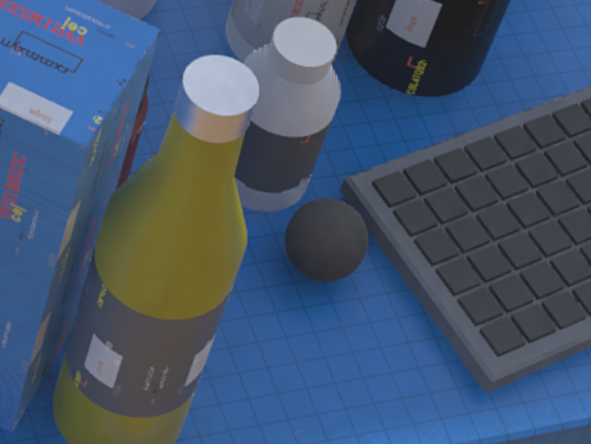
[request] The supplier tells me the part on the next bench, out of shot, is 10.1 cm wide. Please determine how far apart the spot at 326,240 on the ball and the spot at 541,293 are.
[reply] around 11.3 cm
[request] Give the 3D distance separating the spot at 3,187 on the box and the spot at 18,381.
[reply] around 12.3 cm
